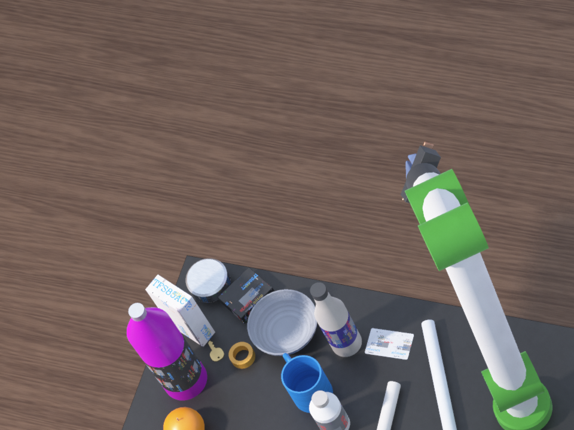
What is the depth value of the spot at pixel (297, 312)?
433 centimetres

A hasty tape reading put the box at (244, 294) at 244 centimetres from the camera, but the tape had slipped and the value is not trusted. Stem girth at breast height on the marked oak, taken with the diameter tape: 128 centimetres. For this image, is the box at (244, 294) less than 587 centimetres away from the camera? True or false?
True

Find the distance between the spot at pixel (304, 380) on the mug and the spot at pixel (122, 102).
174 centimetres

